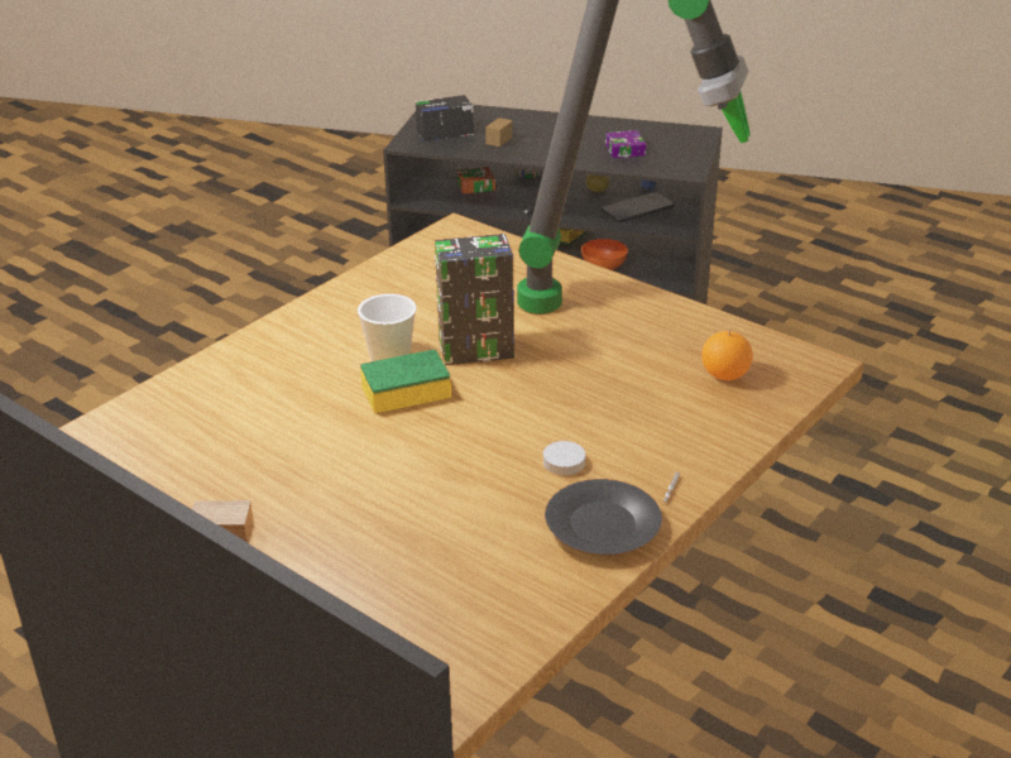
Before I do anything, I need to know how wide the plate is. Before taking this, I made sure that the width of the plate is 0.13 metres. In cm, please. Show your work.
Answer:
Real size = 13.0 cm (your figure)
Answer: 13.0 cm
